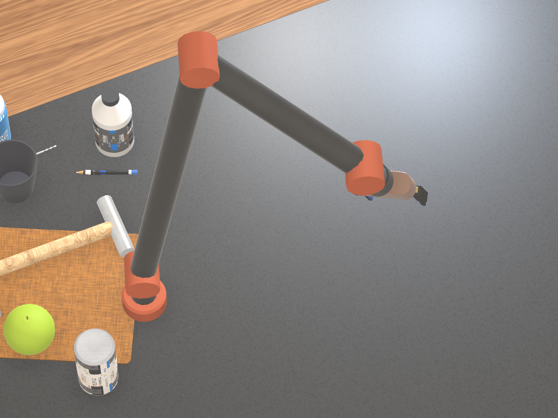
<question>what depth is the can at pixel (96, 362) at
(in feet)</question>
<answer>13.8 feet</answer>
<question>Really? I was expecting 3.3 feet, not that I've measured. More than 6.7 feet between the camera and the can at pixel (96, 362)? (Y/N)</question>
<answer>Y</answer>
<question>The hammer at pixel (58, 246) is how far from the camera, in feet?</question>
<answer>14.5 feet</answer>
